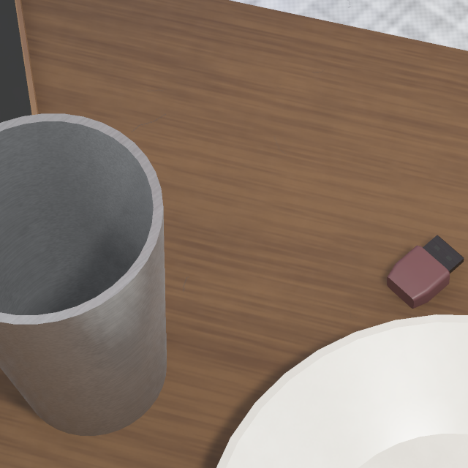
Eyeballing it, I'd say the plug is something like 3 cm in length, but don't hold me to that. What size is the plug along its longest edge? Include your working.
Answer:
Distance from the camera ≈ 57.4 cm
Edges: (399, 296), (450, 246)
Apparent size = sqrt((450 - 399)^2 + (296 - 246)^2) = 71 px
Focal length ≈ 1550 px
True size = distance from the camera * apparent size / focal length = 57.4 * 71 / 1550 = 2.6 cm
